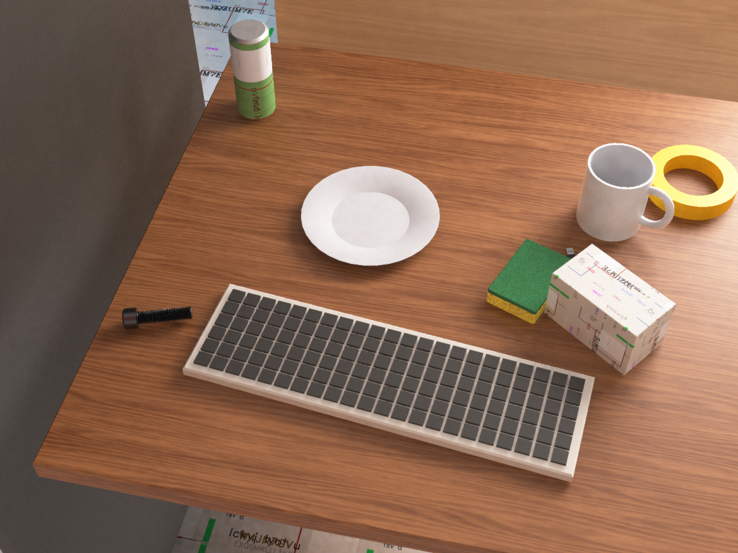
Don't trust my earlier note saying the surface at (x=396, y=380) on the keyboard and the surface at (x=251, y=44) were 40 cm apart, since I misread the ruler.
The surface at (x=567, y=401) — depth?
around 107.7 cm
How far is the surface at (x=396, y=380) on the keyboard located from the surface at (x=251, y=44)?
around 49.5 cm
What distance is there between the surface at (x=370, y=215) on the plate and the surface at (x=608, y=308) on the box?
around 33.6 cm
